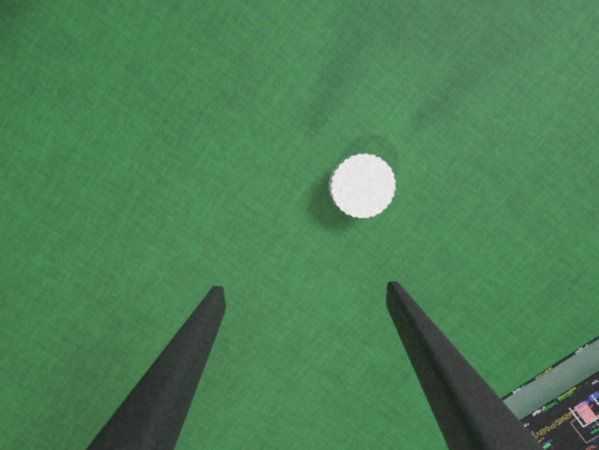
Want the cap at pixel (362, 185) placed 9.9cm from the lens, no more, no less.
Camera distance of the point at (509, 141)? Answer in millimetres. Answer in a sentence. Relative to the camera, the point at (509, 141) sits at a depth of 233 mm.
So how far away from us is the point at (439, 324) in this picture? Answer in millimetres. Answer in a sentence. In camera coordinates, the point at (439, 324) has a depth of 261 mm.
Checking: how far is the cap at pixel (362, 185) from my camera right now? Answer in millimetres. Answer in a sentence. The range from the camera to the cap at pixel (362, 185) is 215 mm.
